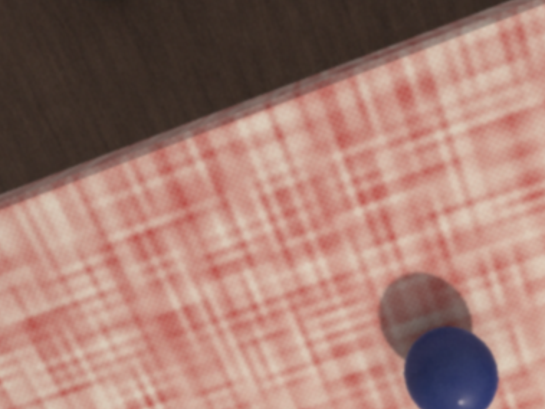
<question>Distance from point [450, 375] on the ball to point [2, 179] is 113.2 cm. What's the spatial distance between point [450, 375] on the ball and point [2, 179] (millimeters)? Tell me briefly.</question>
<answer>From what you told me, 1132mm.</answer>
